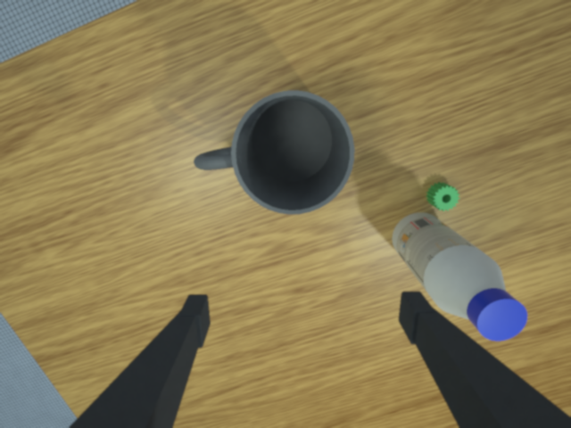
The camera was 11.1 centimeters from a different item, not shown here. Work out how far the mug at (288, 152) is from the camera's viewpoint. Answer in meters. 0.309 metres
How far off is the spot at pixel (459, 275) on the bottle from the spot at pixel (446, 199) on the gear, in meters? 0.108 metres
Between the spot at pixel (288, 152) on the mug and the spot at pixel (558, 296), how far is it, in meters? 0.327 metres
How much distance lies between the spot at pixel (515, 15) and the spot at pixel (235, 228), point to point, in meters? 0.308 metres
